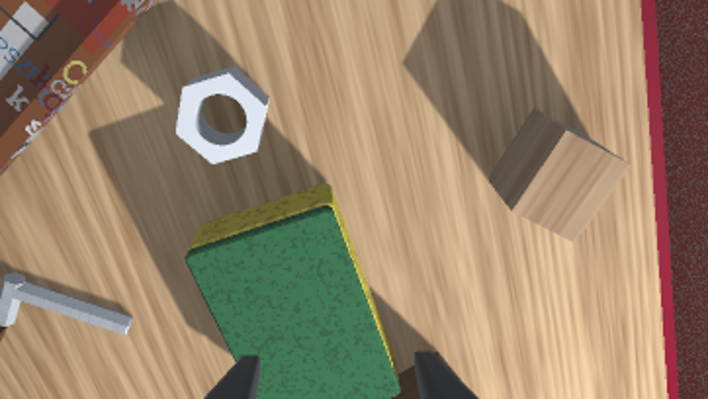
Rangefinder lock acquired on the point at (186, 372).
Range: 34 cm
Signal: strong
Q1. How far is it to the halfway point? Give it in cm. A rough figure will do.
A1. Going by the figure you gave, it's 17 cm.

